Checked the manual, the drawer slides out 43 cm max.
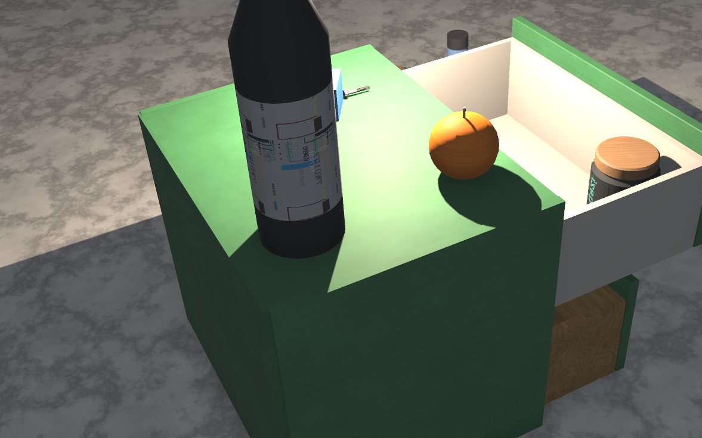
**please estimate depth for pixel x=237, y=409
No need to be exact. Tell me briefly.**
Depth: 100 cm.

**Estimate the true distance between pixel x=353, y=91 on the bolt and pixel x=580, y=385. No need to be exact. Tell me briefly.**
Around 41 cm.

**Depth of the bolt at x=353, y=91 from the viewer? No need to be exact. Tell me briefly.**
Maybe 96 cm.

